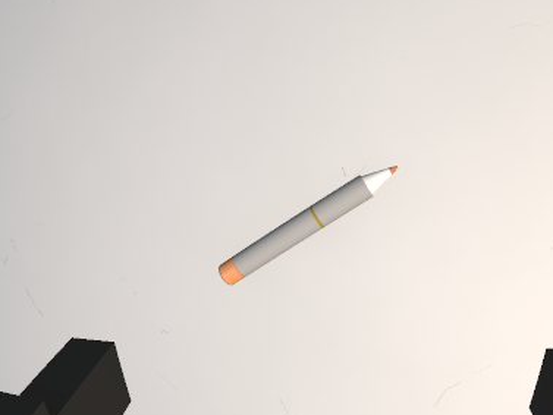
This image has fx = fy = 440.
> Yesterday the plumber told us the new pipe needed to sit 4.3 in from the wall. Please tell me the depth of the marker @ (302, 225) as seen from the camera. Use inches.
7.4 in
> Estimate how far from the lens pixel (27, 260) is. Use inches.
9.1 in
